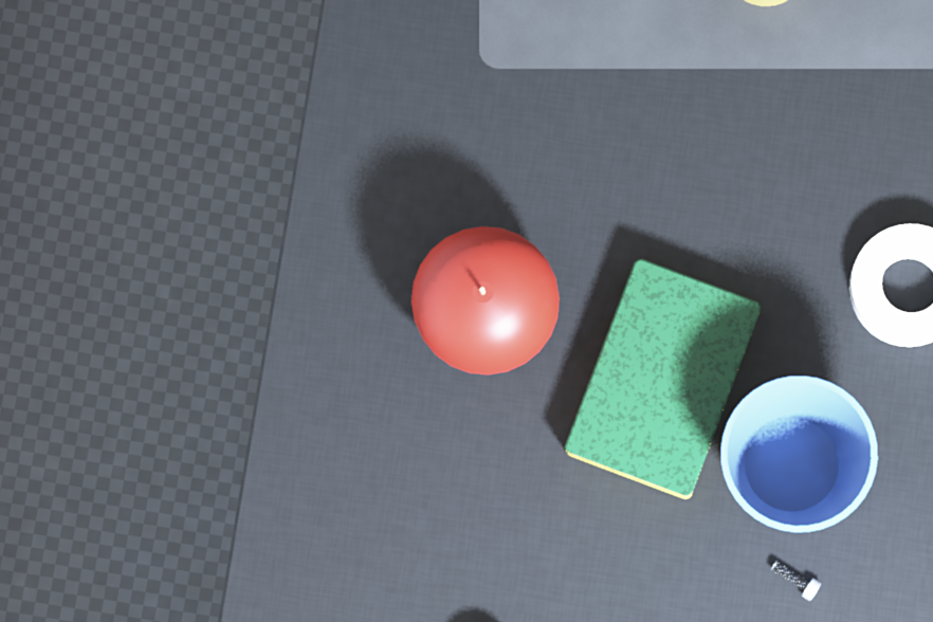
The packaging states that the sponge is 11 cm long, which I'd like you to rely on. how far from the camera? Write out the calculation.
Physical span = 11.0 cm (your figure)
Edge pixels: (625, 476), (699, 280)
Apparent span = sqrt((699 - 625)^2 + (476 - 280)^2) = 210 px
Focal length ≈ 3420 px
Distance = focal length * physical span / apparent span = 3420 * 11.0 / 210 = 179.1 cm
